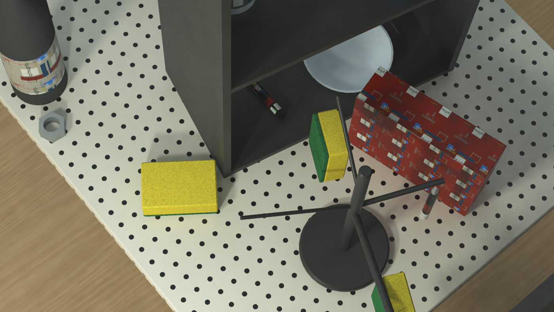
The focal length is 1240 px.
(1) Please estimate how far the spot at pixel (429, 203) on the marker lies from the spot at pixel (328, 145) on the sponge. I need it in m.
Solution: 0.2 meters
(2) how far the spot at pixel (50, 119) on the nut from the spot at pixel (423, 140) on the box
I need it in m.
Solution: It's about 0.58 meters.
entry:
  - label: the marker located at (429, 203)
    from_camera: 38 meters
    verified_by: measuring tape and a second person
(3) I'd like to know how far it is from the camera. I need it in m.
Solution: I think there's been a mix-up: it looks like 1.75 meters, not 38 meters.
